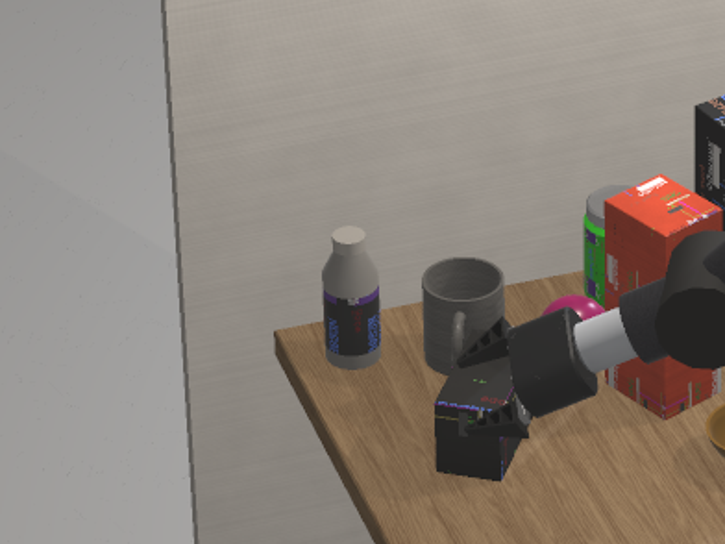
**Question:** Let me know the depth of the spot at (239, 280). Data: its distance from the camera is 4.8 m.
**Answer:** 4.8 m

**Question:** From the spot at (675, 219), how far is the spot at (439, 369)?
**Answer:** 0.29 m

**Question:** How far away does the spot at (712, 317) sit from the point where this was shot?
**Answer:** 4.01 m

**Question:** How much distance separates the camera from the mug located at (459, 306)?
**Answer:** 4.34 m

